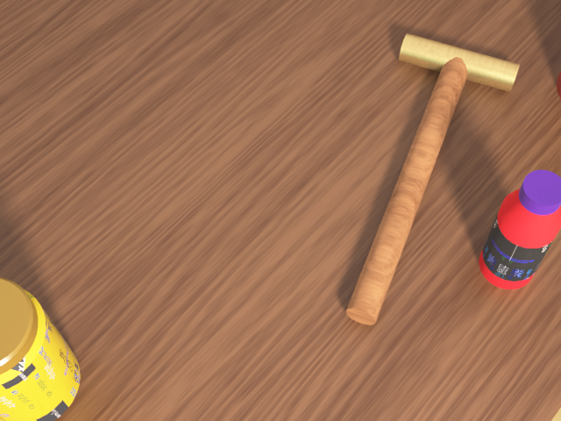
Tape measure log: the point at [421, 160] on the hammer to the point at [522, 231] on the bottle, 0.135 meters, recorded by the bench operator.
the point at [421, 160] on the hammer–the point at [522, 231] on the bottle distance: 0.135 meters
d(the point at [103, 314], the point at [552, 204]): 0.355 meters
